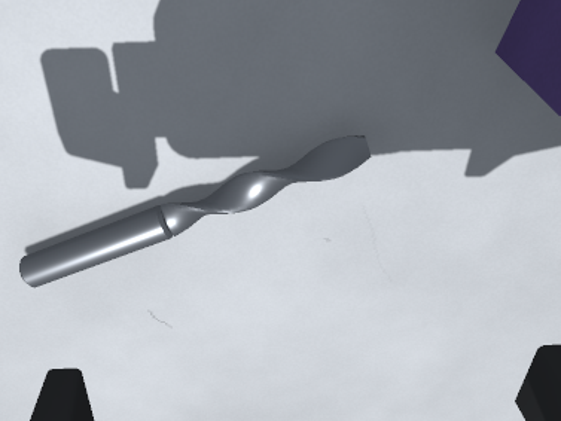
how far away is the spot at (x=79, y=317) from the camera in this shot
0.173 m
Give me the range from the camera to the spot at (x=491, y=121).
0.147 m
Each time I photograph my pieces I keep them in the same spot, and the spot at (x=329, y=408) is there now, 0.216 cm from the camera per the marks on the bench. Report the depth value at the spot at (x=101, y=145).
0.138 m
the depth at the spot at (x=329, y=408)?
It looks closer to 0.216 m, so I'd double-check that 0.216 cm.
